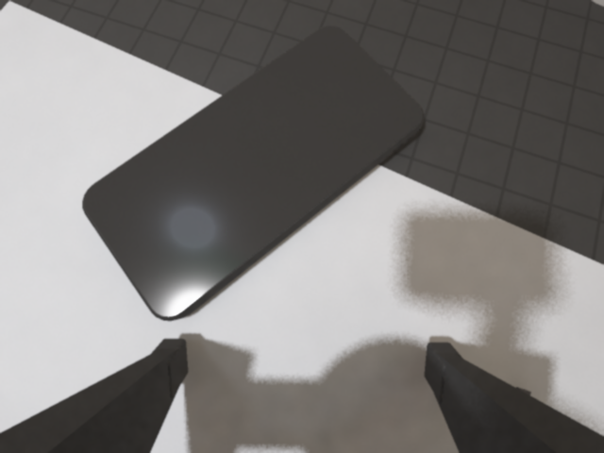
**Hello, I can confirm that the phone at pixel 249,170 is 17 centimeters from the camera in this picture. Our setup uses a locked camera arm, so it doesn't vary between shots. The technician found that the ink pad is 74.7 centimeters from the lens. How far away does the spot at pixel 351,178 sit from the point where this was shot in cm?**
16.9 centimeters

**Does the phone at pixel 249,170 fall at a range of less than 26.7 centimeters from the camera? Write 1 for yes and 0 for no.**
1

